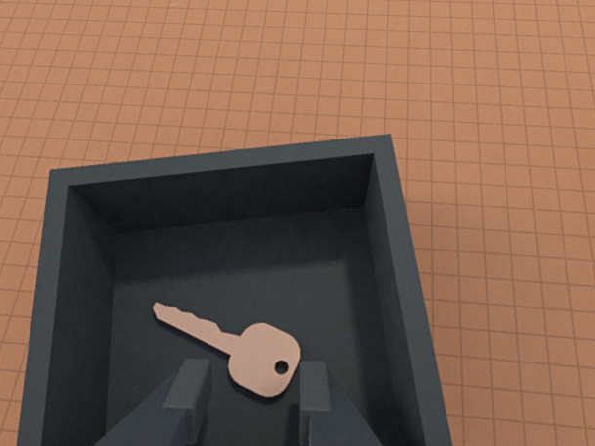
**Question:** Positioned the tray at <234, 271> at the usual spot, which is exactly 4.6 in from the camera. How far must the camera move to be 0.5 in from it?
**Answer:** 4.1 in

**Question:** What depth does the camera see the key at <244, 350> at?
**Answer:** 4.2 in

